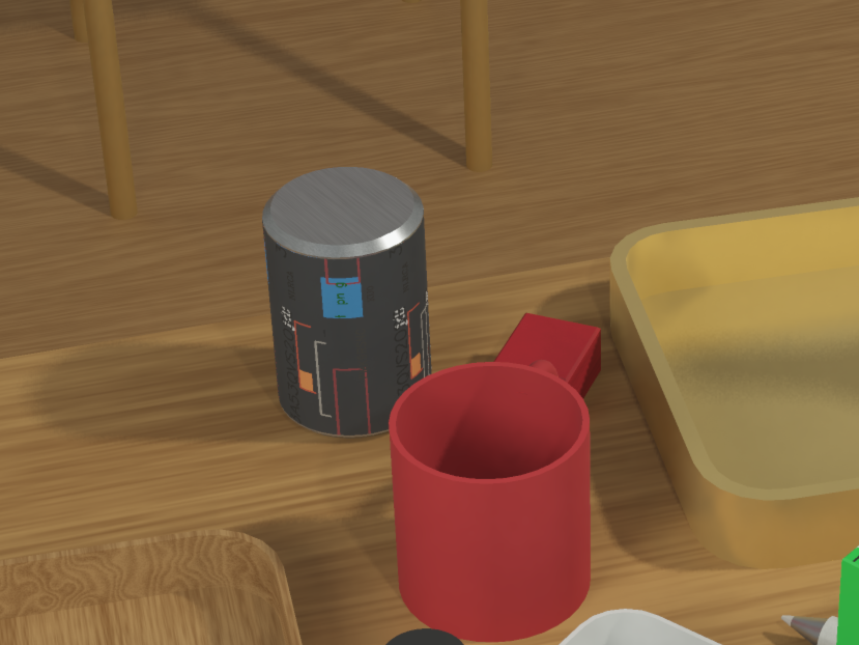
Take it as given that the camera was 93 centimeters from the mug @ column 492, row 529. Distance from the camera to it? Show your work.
Distance from the camera = 93.0 cm, as given
There's nothing to calculate: the depth is 93.0 cm.
